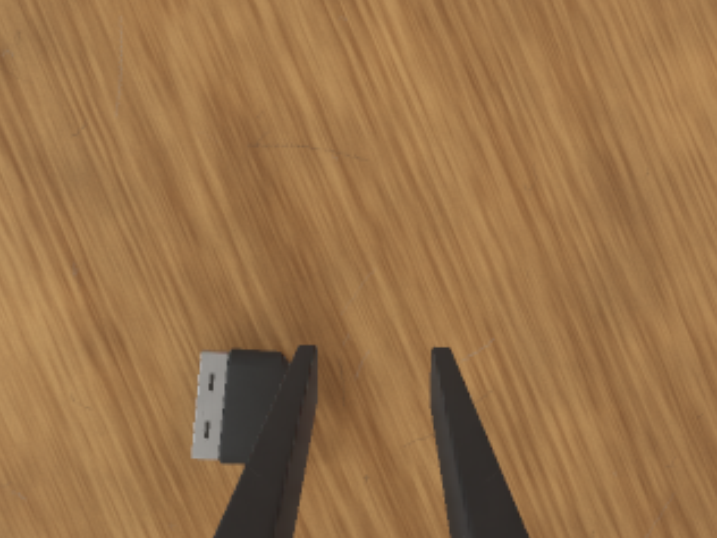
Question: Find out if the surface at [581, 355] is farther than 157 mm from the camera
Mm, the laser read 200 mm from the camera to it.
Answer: Yes

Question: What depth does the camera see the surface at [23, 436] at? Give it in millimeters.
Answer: ~179 mm

